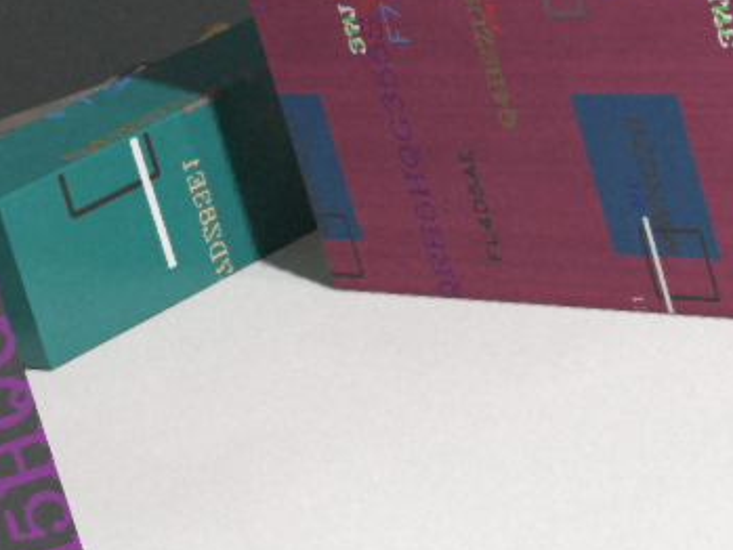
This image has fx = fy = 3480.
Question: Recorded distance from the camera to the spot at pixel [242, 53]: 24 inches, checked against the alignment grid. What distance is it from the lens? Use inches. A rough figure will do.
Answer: 24

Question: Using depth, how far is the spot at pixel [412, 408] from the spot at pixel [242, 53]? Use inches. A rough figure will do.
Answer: 5

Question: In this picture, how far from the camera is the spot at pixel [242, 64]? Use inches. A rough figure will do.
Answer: 24

